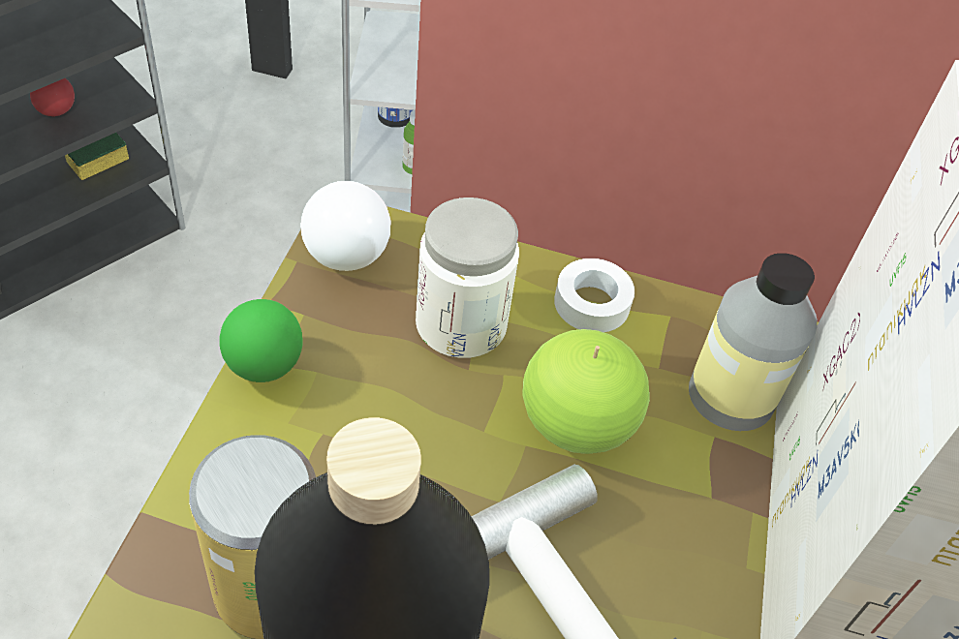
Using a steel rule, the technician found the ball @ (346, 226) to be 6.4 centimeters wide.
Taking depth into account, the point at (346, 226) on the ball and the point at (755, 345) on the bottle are 28.4 centimeters apart.
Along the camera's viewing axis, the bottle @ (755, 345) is 64.7 centimeters out.
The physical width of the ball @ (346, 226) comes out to 6.4 centimeters.
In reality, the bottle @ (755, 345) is 5.6 centimeters wide.
